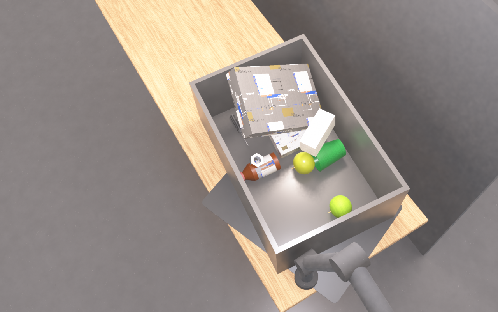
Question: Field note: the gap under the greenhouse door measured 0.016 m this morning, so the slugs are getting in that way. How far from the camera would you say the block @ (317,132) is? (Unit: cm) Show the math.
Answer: Actual span ≈ 13.8 cm
Endpoints: (306, 151), (329, 112)
Span in pixels = sqrt((329 - 306)^2 + (151 - 112)^2) = 45 px
Focal length ≈ 490 px
Depth = focal length * actual span / span in pixels = 490 * 13.8 / 45 = 150.3 cm
